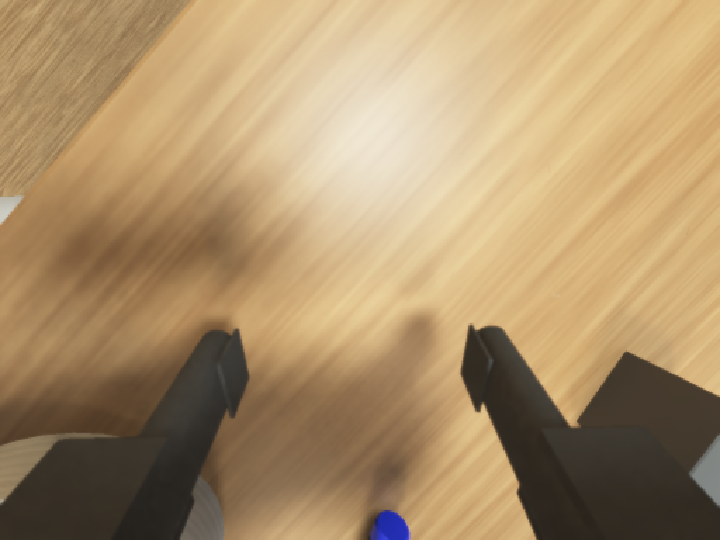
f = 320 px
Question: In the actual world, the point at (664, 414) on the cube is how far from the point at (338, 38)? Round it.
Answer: 18 centimetres.

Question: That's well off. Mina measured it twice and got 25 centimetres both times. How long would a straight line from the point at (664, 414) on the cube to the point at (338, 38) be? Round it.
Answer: 25 centimetres.

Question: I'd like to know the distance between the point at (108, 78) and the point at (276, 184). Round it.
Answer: 99 centimetres.

